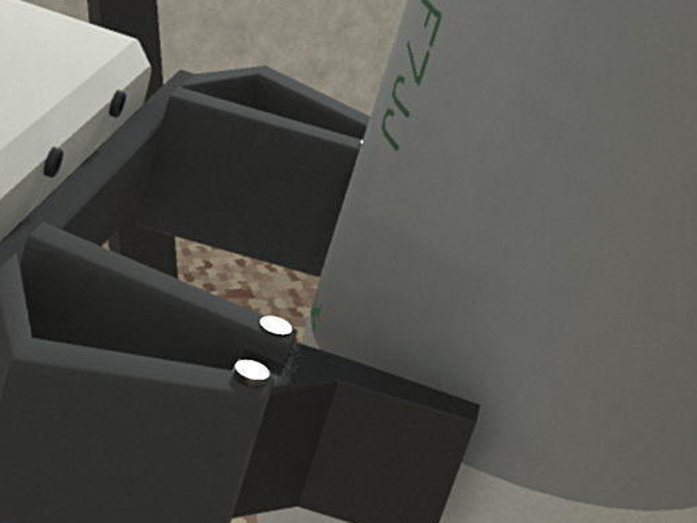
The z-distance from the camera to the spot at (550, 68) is 22.2 cm.
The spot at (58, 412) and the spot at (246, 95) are 13.7 cm apart.
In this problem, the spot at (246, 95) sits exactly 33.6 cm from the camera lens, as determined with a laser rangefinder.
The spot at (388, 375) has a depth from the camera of 23.8 cm.
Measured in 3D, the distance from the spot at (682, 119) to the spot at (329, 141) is 10.3 cm.
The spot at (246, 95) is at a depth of 33.6 cm.
